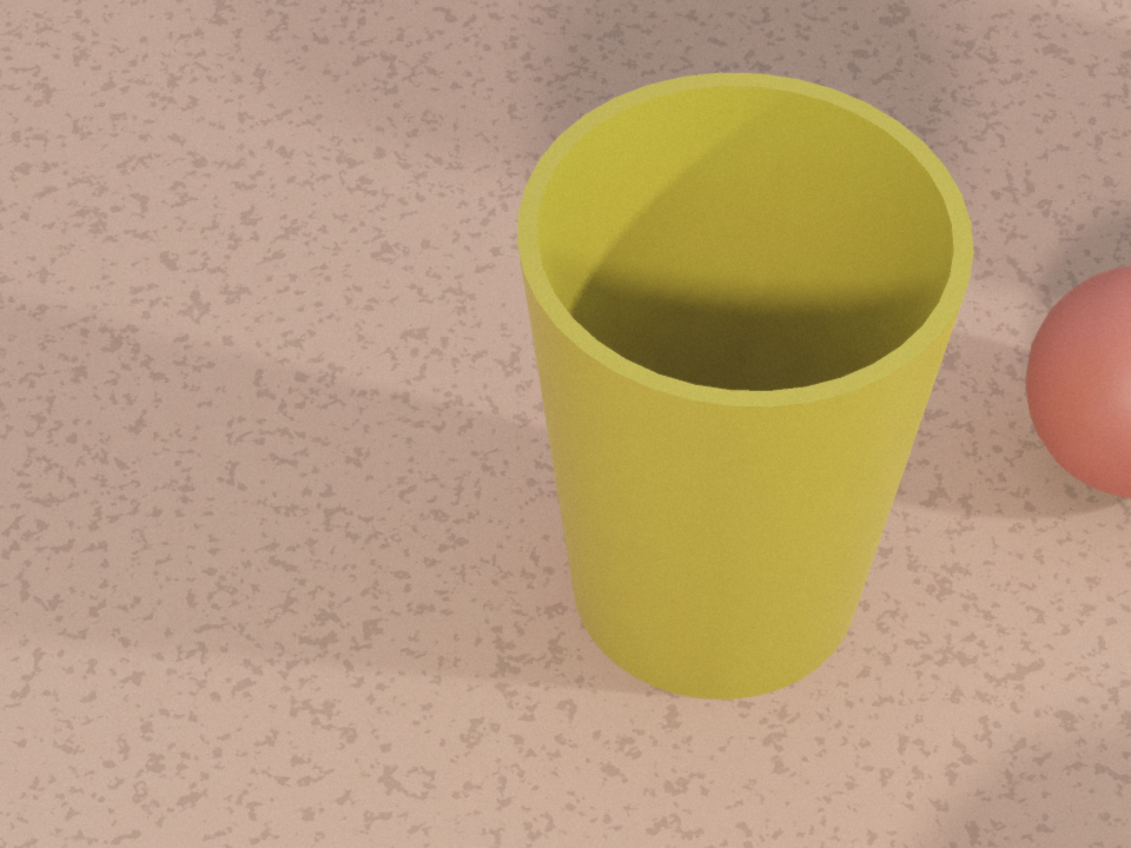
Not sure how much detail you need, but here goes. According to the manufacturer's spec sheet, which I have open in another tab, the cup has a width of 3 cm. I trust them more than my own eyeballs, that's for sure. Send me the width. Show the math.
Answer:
Actual size ≈ 3.0 cm (from the question)
There's nothing to calculate: the width is 3.0 cm.
